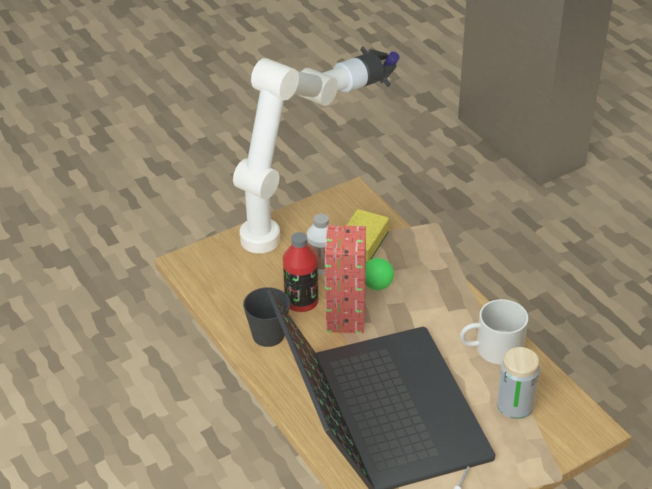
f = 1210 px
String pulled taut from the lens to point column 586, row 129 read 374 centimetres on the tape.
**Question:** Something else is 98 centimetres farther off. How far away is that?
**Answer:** 472 centimetres.

